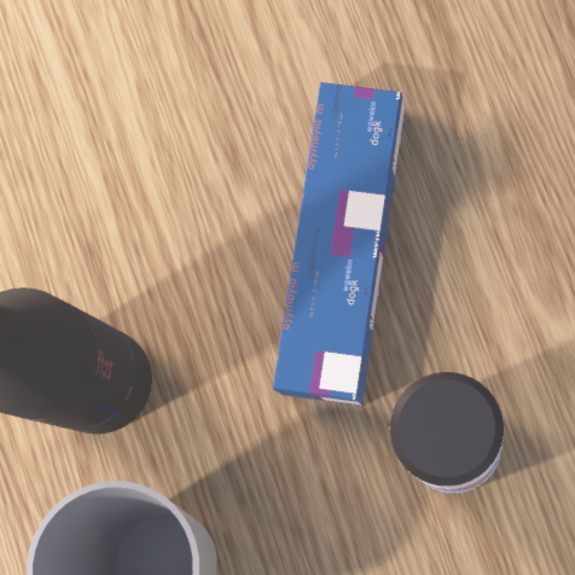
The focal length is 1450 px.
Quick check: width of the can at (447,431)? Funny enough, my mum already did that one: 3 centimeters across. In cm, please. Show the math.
True size = 3.0 cm (your figure)
No estimate is needed, so the answer is 3.0 cm.
